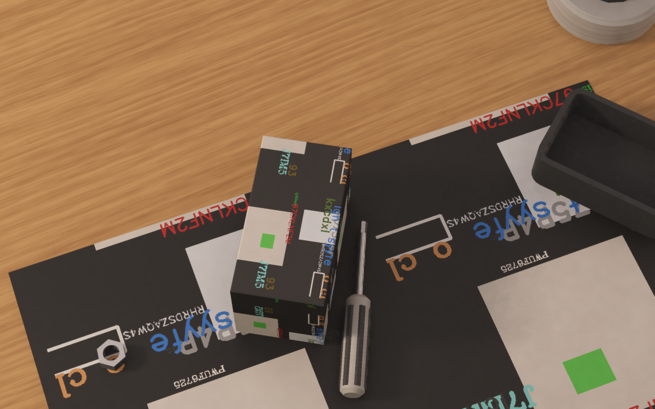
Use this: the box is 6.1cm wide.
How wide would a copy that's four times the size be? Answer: 24.4cm.
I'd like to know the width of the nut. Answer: ~1.6cm.
